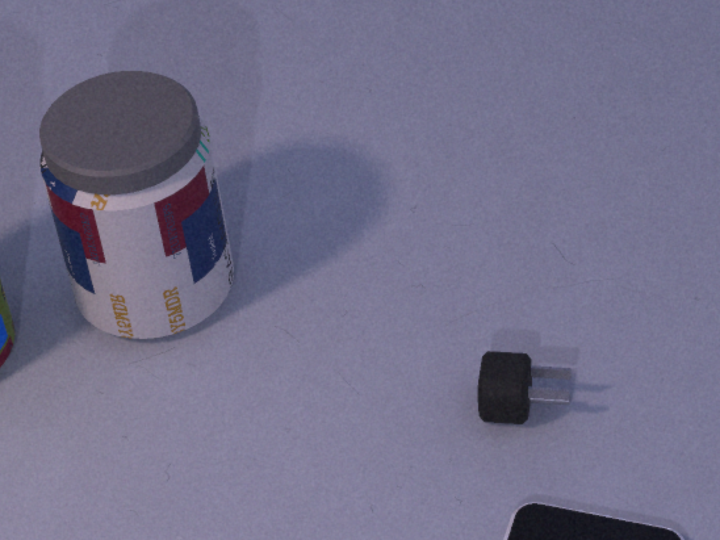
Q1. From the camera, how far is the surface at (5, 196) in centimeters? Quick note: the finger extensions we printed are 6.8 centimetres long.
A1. 106.4 cm.

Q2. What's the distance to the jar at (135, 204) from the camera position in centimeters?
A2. 91.2 cm.

